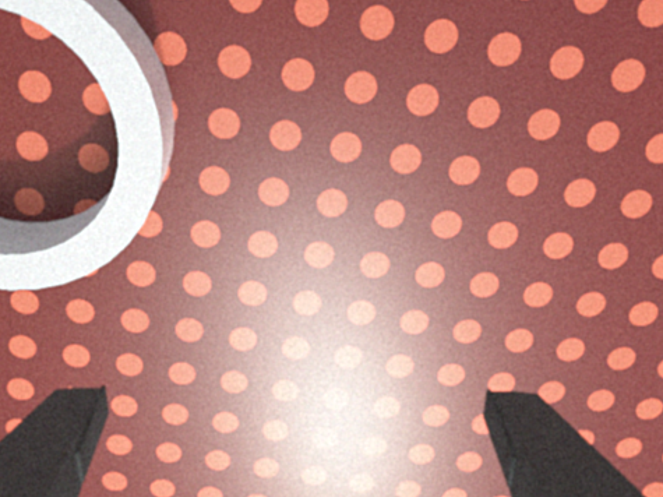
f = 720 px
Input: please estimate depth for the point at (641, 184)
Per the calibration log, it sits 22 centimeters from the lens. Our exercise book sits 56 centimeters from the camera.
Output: 22 centimeters
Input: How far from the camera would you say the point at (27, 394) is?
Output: 24.5 centimeters
